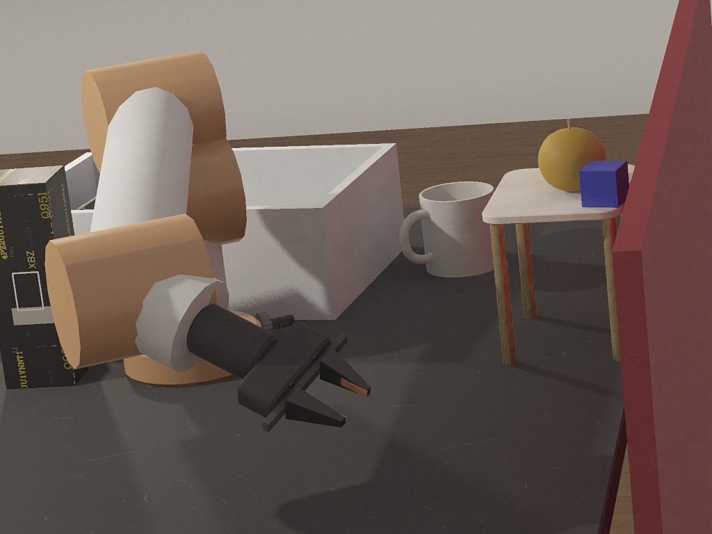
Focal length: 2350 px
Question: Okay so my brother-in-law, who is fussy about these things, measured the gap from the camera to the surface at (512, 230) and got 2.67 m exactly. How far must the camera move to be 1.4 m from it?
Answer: 1.27 m.

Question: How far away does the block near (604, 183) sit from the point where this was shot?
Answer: Around 2.16 m.

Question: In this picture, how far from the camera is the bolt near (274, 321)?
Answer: Around 2.38 m.

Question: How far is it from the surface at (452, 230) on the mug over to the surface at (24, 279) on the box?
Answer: Around 0.48 m.

